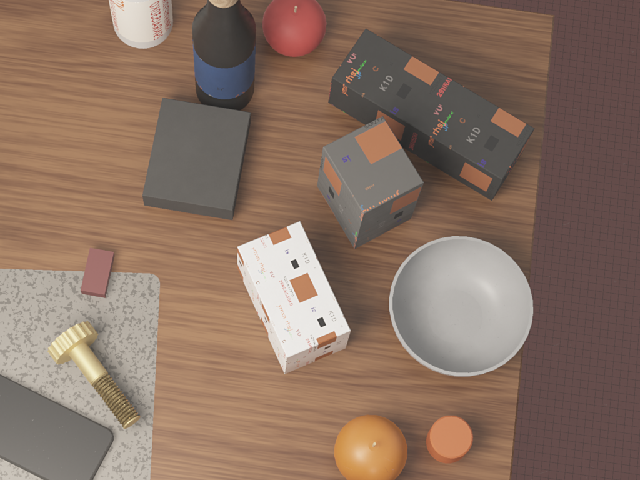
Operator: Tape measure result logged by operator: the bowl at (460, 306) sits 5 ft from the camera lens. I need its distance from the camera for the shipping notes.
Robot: 5 ft
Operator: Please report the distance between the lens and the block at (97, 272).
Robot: 4.9 ft
